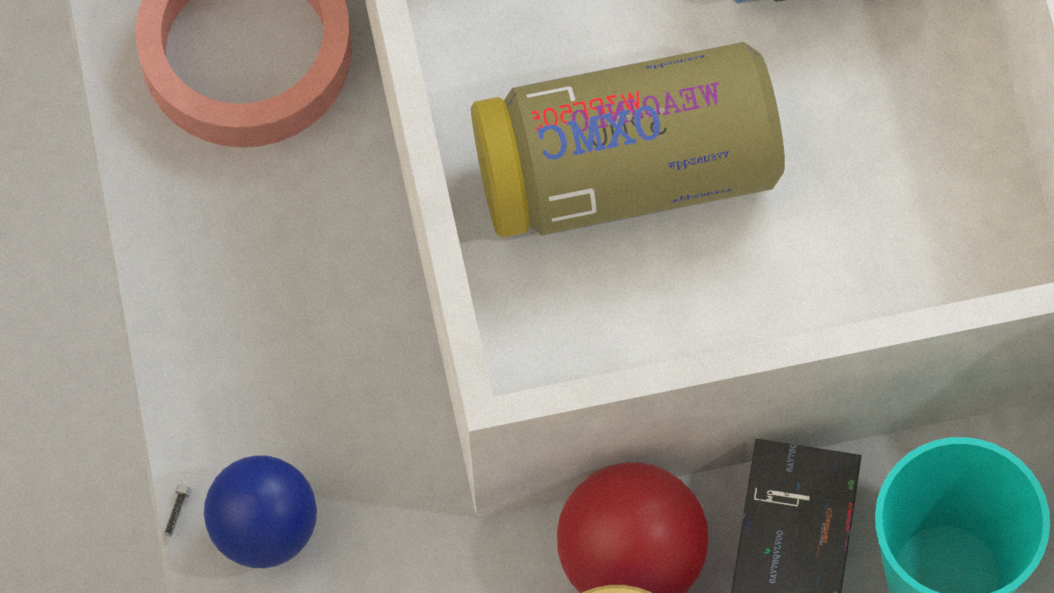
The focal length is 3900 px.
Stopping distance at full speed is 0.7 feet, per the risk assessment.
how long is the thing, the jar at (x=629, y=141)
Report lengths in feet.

0.4

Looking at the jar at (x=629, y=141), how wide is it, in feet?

0.2

